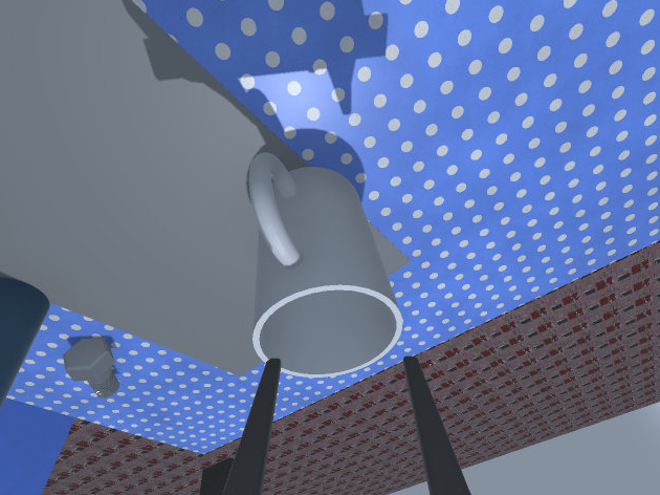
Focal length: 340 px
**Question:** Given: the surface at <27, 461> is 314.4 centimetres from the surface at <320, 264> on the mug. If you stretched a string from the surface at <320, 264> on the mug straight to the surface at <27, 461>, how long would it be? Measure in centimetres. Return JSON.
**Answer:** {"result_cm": 314.4}

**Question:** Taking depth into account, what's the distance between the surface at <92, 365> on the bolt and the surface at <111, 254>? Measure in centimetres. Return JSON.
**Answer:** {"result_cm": 13.4}

